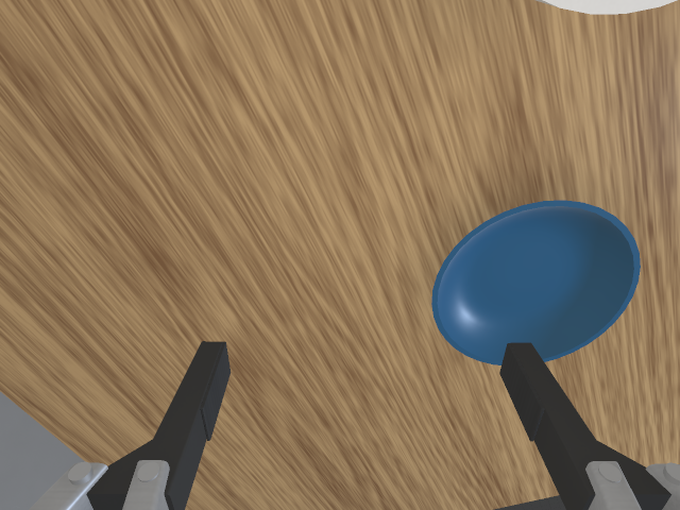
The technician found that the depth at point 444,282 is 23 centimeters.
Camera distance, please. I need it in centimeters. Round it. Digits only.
23
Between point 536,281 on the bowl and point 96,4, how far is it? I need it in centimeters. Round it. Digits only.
25
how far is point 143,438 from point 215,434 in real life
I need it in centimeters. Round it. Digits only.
6
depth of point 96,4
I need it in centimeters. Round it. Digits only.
18
